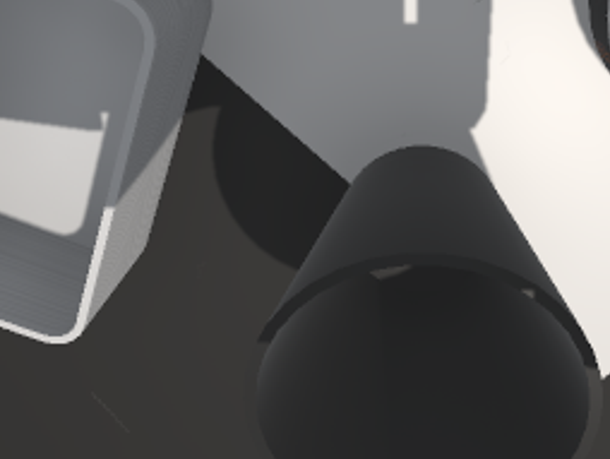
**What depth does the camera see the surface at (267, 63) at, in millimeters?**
Somewhere near 252 mm.

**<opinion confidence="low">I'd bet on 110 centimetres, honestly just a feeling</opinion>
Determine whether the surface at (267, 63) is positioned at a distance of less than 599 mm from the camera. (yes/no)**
yes

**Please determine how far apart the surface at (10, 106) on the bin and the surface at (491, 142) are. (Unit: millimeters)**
Somewhere around 165 mm.

